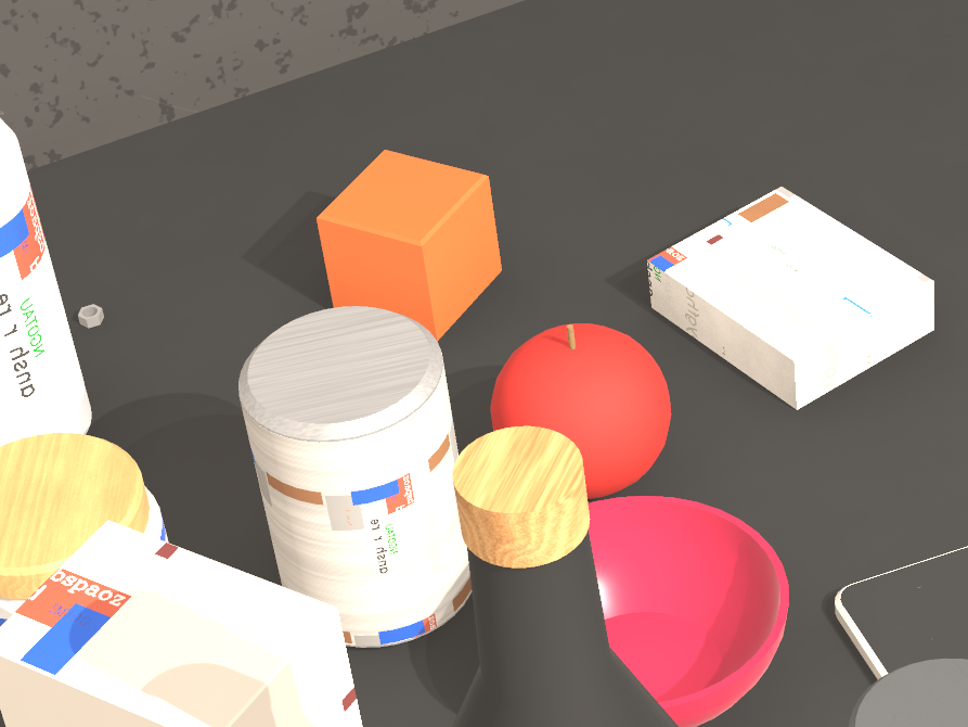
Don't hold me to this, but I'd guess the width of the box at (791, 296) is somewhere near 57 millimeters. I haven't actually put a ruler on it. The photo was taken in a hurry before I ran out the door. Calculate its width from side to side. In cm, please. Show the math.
Distance ≈ 111.2 cm
Endpoints: (702, 230), (883, 358)
Apparent span = √((883 - 702)² + (358 - 230)²) = 222 px
Focal length ≈ 2730 px
Real span = distance · apparent span / focal length = 111.2 · 222 / 2730 = 9.0 cm
